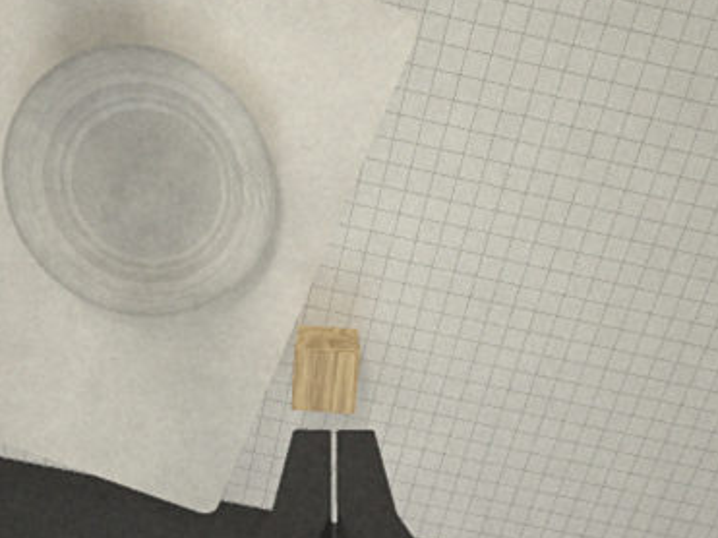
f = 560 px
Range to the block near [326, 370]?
0.4 metres

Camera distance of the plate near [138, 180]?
0.39 metres

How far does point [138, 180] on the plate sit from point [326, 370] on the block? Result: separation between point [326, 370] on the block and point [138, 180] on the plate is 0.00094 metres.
0.00094 metres can't be right. It looks like about 0.19 metres.

